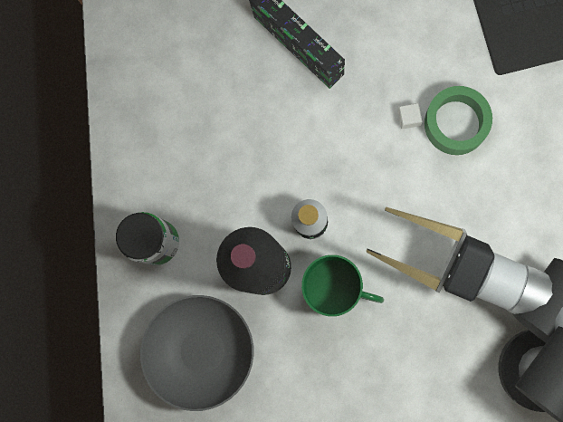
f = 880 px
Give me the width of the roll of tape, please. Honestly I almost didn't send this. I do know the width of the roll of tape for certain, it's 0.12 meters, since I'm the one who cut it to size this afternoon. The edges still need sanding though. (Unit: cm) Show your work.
True span = 12.0 cm (as stated)
There's nothing to calculate: the width is 12.0 cm.
